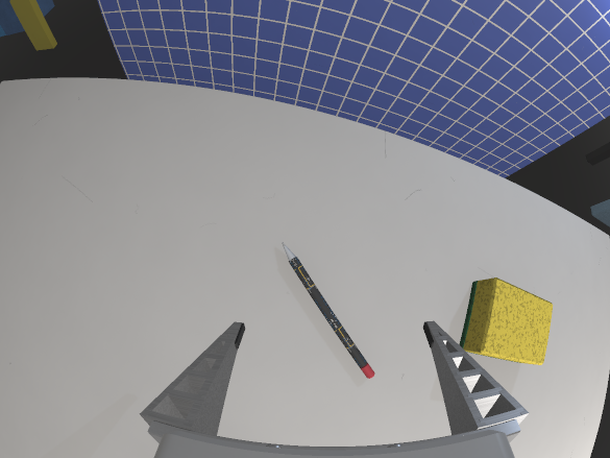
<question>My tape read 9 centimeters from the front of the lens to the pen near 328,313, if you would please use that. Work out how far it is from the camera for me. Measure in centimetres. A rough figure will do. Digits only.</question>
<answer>9</answer>
